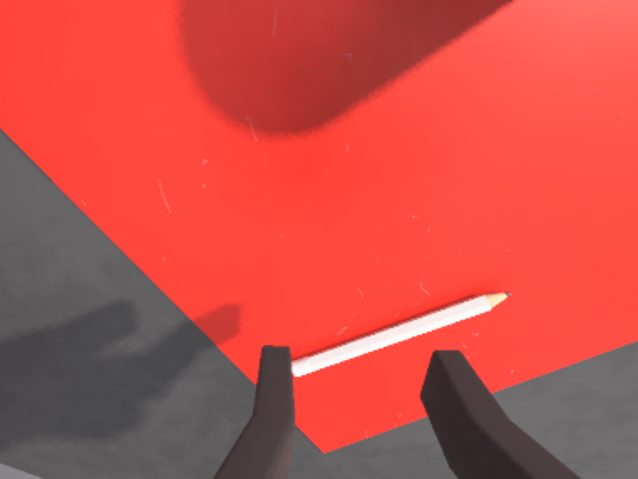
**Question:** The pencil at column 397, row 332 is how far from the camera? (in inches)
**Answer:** 8 inches.

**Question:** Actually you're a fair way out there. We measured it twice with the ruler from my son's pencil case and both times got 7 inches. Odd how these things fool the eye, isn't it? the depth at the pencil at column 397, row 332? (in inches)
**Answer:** 7 inches.

